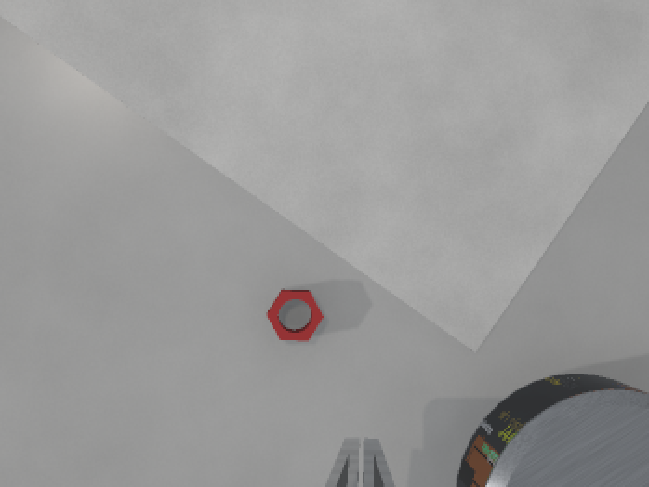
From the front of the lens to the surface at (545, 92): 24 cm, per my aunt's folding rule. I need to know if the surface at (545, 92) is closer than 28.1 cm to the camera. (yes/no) Yes
